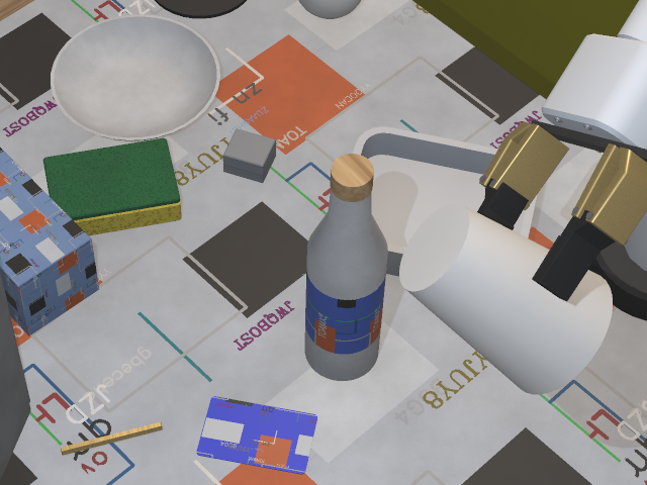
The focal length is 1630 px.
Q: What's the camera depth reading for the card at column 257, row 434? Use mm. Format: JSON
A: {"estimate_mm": 1272}
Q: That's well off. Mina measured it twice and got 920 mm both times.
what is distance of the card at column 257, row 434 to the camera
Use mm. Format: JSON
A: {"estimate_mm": 920}
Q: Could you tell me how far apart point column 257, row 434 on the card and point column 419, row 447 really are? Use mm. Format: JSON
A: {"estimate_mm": 91}
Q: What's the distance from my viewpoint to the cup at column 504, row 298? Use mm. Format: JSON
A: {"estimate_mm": 682}
